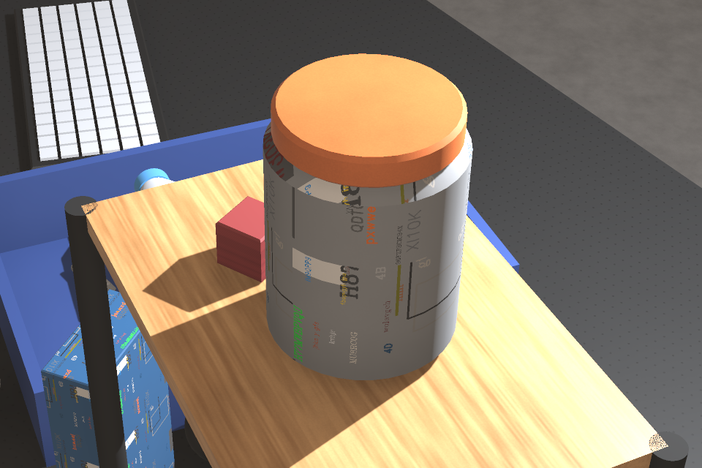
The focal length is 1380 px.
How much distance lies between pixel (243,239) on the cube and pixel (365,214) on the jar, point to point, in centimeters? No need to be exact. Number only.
12
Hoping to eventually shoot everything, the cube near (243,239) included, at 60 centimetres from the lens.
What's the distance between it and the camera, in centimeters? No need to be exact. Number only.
65
